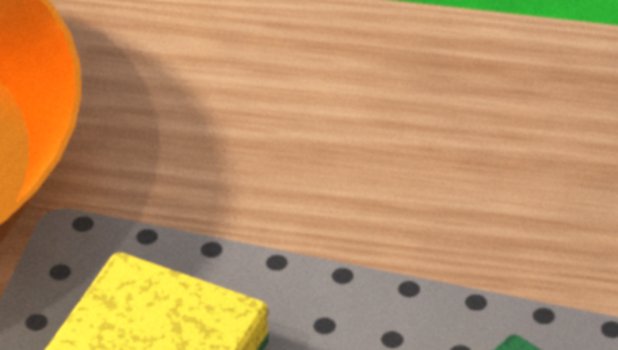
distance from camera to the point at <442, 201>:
108.4 centimetres
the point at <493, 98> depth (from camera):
113.2 centimetres
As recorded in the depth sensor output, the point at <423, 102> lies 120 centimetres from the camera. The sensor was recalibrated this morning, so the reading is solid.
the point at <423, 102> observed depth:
120 centimetres
